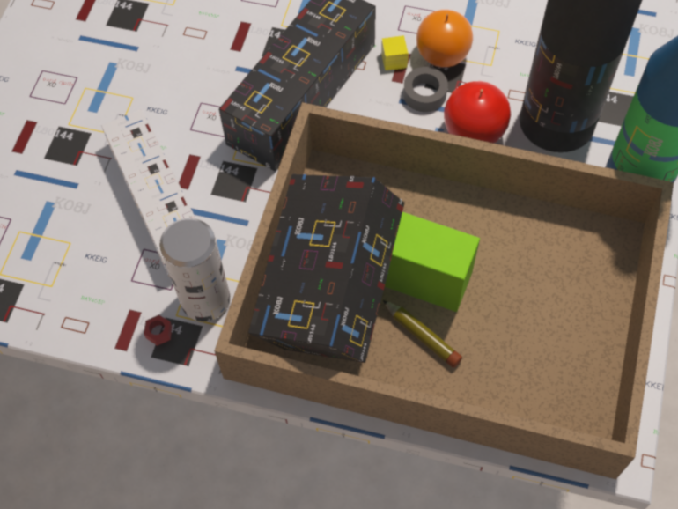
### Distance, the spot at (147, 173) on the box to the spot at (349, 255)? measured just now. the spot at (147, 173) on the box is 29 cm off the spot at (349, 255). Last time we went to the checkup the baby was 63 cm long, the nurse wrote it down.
It comes to 29 cm.

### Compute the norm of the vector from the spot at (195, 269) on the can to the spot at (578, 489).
It comes to 43.2 cm.

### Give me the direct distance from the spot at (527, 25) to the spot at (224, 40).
Straight line: 37.6 cm.

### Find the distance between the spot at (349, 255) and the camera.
That's 94 cm.

